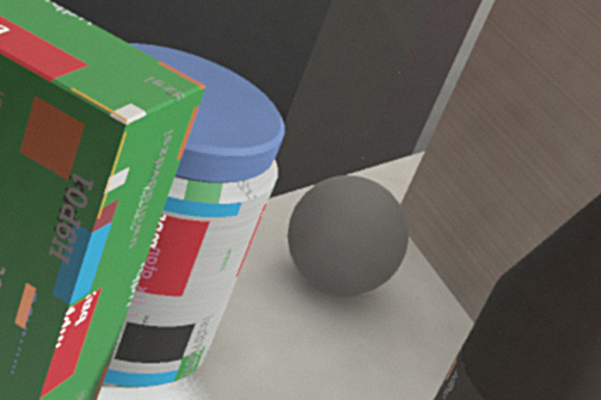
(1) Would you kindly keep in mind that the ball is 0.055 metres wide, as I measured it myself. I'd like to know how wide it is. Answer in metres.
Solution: 0.055
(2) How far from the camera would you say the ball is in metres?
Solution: 0.572
